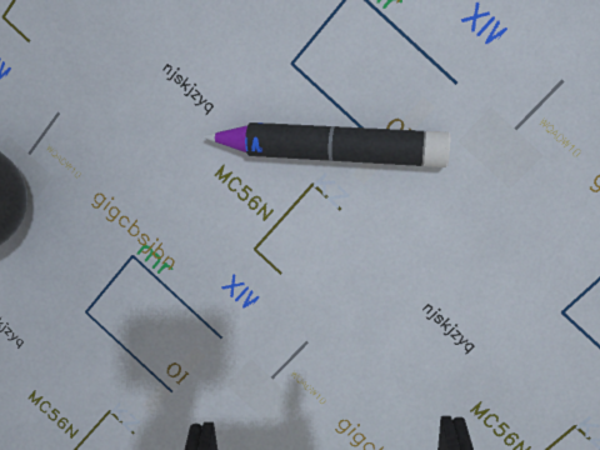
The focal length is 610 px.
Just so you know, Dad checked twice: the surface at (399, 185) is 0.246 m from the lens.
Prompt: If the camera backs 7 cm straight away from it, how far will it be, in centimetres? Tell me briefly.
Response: That would be 31.6 cm.

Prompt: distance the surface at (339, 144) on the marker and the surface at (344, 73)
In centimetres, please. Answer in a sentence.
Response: The Euclidean distance from the surface at (339, 144) on the marker to the surface at (344, 73) measures 3.1 cm.

